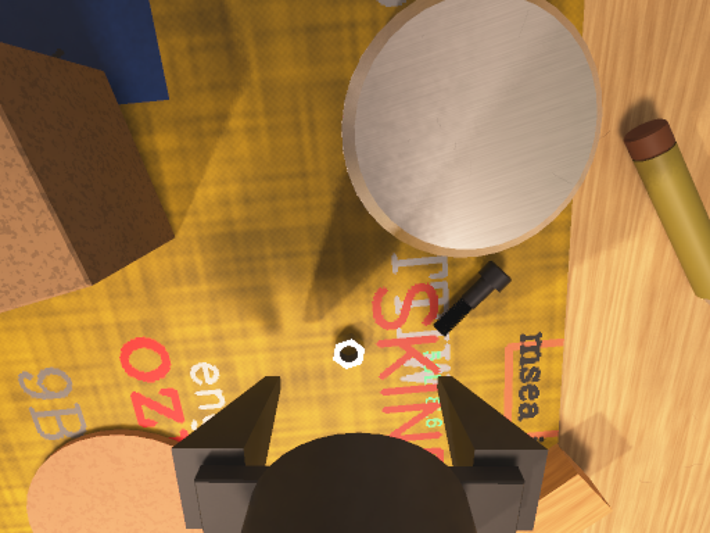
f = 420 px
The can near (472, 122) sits 5.2 in from the camera.
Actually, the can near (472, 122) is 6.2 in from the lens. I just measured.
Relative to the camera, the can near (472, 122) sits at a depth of 6.2 in.
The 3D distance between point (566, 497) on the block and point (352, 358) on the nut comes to 5.6 in.
